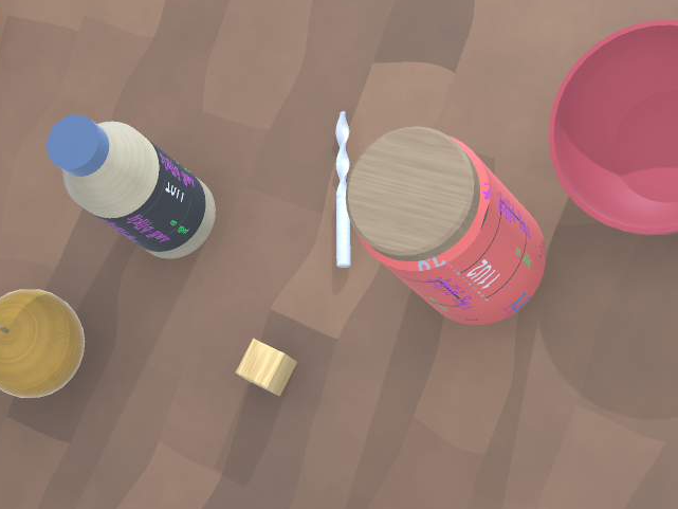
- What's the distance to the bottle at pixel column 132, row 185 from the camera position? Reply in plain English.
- That's 1.34 metres.
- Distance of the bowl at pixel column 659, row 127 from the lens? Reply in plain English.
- It's 1.35 metres away.
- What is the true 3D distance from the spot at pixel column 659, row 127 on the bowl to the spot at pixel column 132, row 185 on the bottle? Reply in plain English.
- It's about 0.28 metres.
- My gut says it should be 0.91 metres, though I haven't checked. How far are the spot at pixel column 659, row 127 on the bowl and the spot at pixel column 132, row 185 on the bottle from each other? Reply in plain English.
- Around 0.28 metres, point to point.
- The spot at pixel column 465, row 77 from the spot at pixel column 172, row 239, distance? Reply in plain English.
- About 0.19 metres apart.
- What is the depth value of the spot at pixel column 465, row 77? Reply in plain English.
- It's 1.4 metres away.
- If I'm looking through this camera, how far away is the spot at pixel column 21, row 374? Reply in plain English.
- The spot at pixel column 21, row 374 sits about 1.39 metres away.
